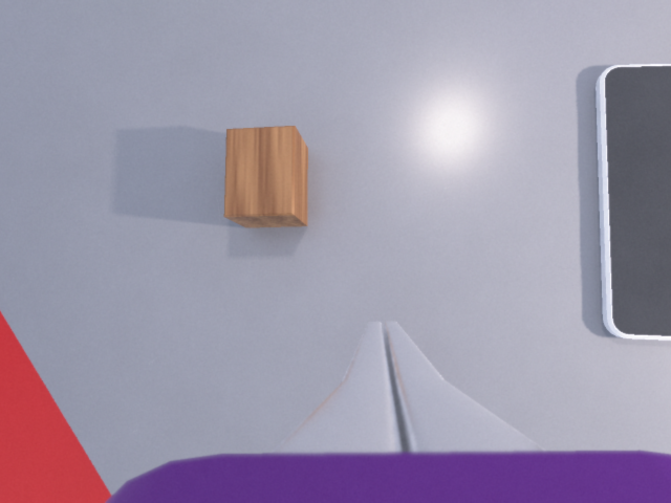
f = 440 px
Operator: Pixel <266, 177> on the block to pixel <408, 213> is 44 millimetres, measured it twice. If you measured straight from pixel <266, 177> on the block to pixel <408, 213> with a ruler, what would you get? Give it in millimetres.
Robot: 44 millimetres
